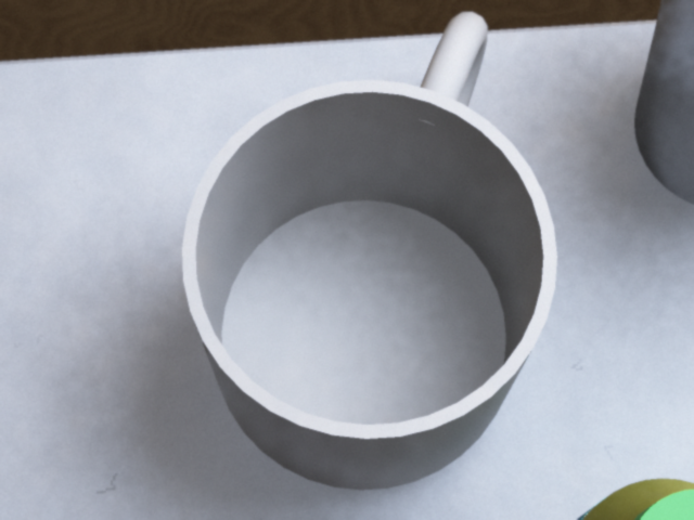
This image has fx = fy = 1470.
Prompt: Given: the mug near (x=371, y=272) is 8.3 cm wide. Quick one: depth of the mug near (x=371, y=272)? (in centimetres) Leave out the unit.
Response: 40.8

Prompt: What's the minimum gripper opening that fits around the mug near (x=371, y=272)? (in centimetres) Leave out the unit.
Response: 8.3

